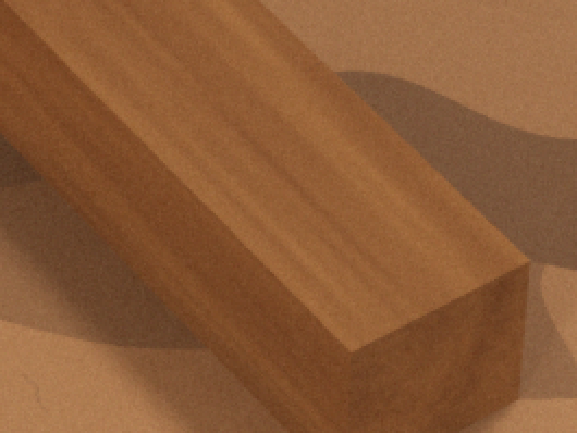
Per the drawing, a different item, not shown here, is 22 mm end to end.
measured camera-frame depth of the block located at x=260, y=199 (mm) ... 610
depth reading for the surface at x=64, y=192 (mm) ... 644
